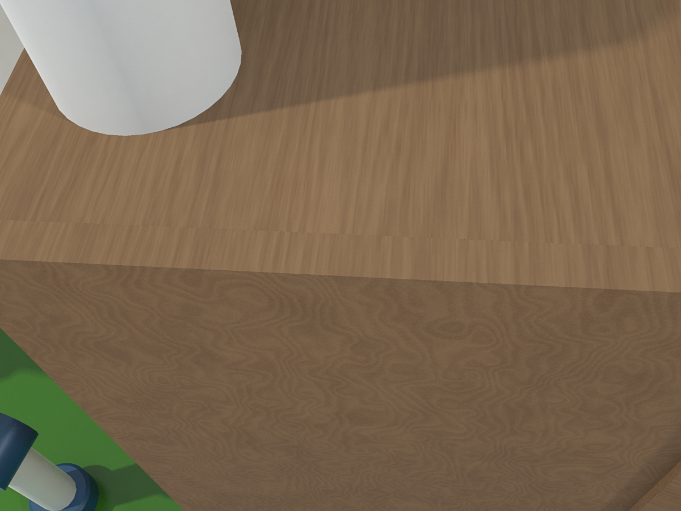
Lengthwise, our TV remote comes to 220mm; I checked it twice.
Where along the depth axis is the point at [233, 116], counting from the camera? Approximately 259mm.
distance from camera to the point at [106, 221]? Approximately 236mm.
